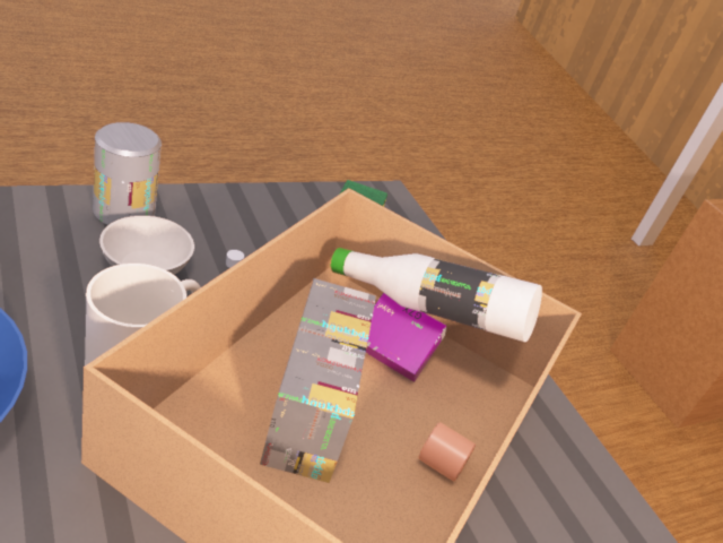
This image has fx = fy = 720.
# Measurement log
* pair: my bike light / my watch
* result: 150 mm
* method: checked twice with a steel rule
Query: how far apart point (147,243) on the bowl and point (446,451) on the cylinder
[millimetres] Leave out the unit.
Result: 429
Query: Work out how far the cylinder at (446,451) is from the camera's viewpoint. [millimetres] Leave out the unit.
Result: 686
